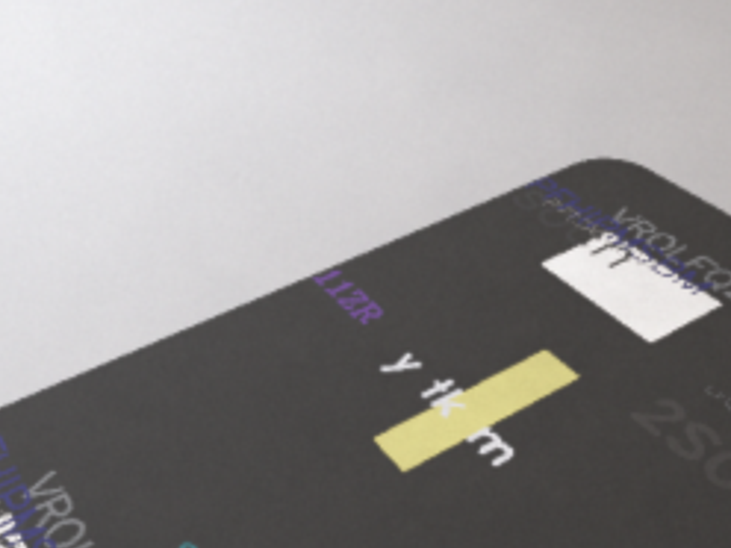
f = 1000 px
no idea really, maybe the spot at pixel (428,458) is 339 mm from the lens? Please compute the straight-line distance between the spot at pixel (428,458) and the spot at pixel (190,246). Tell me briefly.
About 122 mm, straight-line.
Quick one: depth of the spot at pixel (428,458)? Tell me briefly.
Roughly 262 mm from the viewpoint.
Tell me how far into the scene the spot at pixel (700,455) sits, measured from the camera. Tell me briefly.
Maybe 261 mm.
